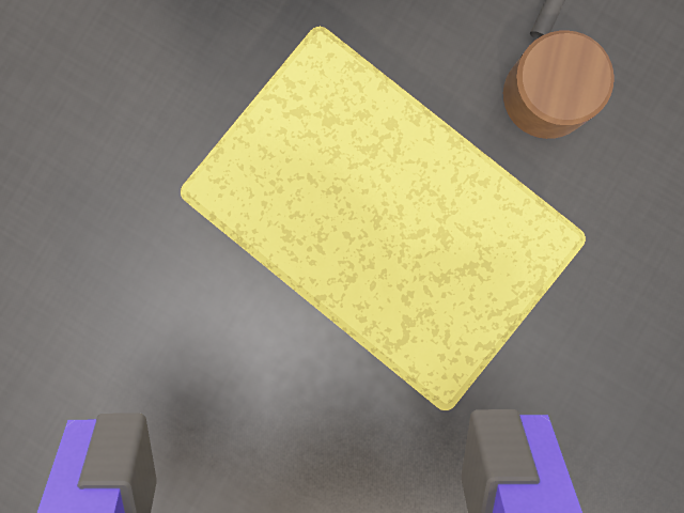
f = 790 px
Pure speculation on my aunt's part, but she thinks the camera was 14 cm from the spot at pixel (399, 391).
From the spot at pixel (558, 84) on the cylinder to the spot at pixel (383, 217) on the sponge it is 6.5 cm.
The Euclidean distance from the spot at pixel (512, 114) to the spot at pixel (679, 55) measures 5.5 cm.
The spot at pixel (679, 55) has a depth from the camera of 24.4 cm.
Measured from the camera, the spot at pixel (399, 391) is 23.6 cm away.
